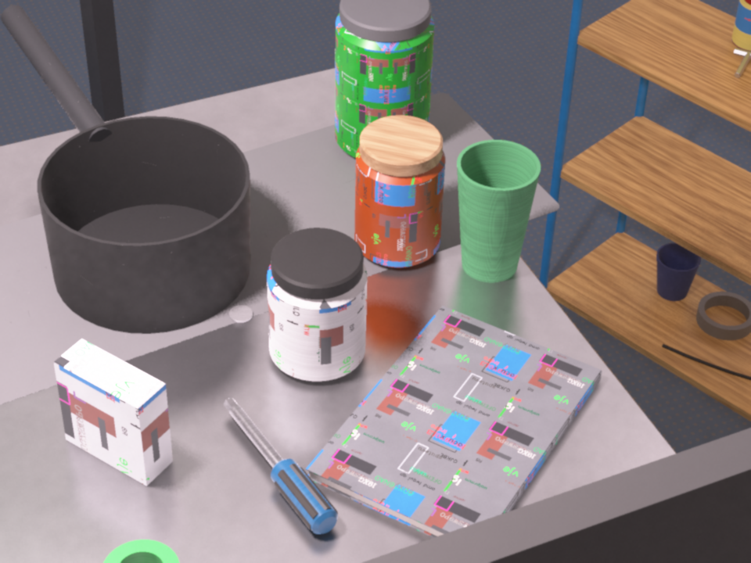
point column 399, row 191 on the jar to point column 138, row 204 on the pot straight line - 25.3 cm
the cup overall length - 11.9 cm
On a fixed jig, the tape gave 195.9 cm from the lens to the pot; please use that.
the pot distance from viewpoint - 195.9 cm
